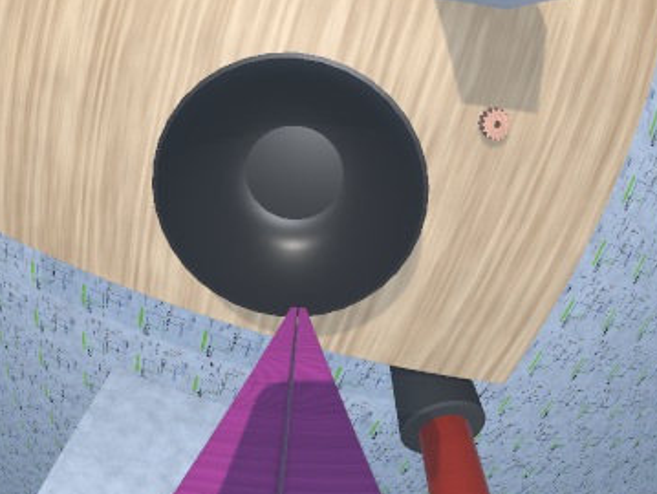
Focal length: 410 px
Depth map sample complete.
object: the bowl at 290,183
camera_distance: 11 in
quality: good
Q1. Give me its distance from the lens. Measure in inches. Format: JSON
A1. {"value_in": 11}

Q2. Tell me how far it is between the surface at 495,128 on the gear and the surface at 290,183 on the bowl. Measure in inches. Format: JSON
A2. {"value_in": 5.7}

